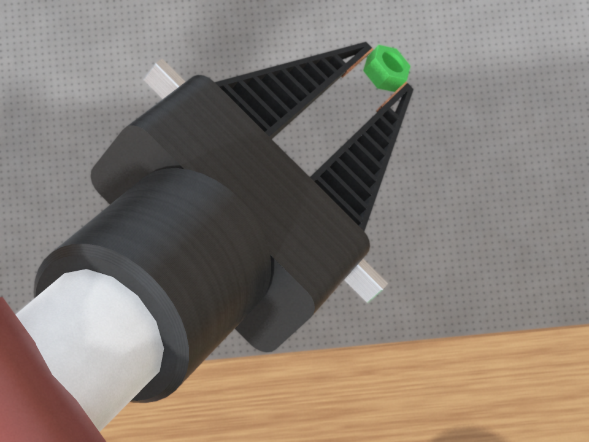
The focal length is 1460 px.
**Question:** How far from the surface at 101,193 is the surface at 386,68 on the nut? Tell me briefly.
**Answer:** ~17.4 cm

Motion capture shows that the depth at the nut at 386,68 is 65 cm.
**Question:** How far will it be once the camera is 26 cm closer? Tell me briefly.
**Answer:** That would be 39 cm.

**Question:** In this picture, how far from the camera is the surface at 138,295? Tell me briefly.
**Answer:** The camera is 47.3 cm from the surface at 138,295.

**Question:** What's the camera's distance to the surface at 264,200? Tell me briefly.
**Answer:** The camera is 53.6 cm from the surface at 264,200.

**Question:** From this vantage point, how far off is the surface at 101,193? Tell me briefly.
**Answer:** 54.8 cm from the camera.

